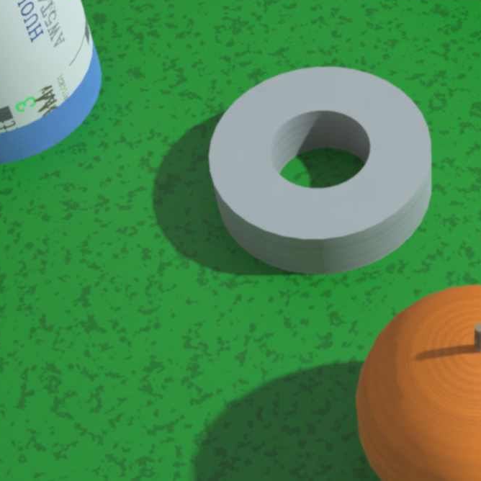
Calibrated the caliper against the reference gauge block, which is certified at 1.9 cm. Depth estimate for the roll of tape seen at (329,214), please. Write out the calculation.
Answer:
Actual span ≈ 6.9 cm
Opposite edges: (210, 170), (430, 170)
Span in pixels = 430 − 210 = 220 px
Focal length ≈ 1300 px
Depth = focal length × actual span / span in pixels = 1300 × 6.9 / 220 = 40.8 cm
